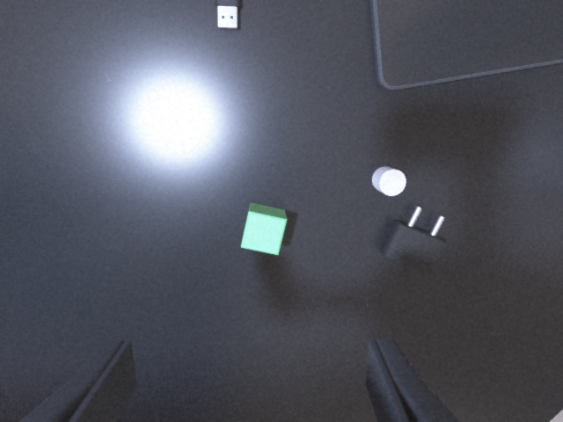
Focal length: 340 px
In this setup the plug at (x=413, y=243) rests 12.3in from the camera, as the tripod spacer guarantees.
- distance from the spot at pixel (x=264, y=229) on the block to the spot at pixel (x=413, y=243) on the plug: 5.5in
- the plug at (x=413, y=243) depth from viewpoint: 12.3in
